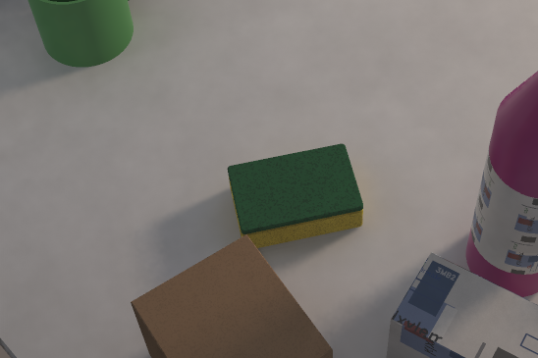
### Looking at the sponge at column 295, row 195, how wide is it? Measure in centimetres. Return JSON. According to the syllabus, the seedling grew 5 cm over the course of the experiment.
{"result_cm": 7}

